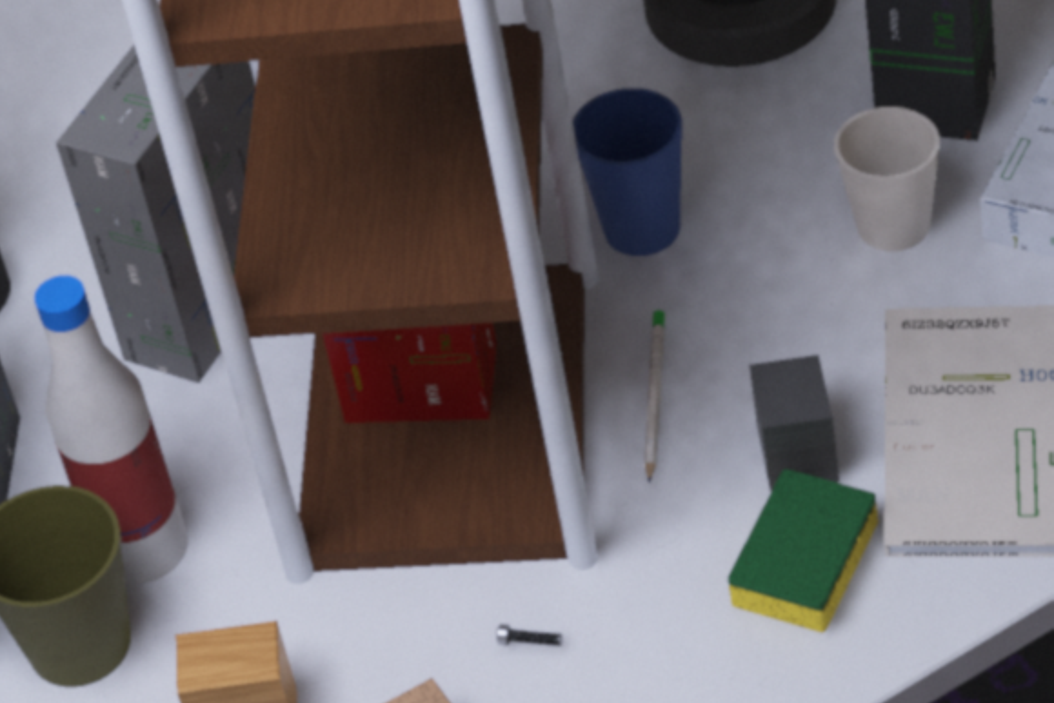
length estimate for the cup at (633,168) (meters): 0.11
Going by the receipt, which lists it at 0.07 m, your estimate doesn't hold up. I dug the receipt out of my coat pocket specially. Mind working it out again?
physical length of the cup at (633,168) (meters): 0.07
